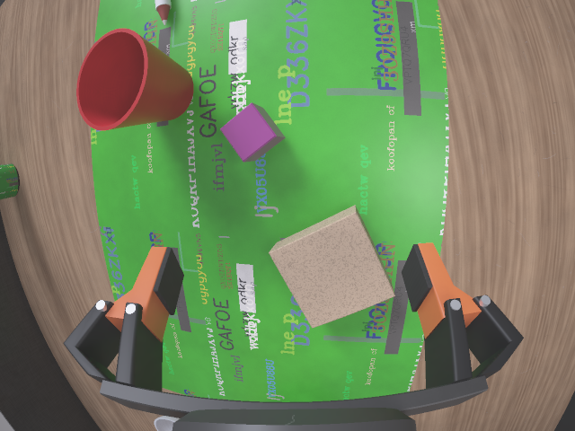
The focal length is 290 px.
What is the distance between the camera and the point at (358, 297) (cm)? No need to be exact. About 21 centimeters.
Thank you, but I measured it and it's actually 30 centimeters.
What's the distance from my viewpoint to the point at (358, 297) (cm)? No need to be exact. 30 centimeters.
